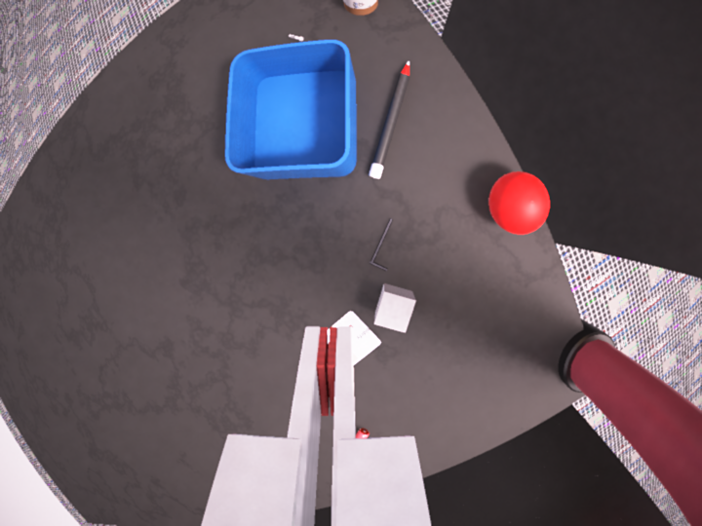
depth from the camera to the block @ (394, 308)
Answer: Its depth is about 33.8 centimeters.
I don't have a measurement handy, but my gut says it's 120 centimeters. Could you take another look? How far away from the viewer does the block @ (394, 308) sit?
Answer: Roughly 33.8 centimeters from the viewpoint.
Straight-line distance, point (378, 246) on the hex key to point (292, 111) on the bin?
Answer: It comes to 18.7 centimeters.
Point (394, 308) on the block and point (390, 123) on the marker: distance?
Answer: Just about 19.9 centimeters.
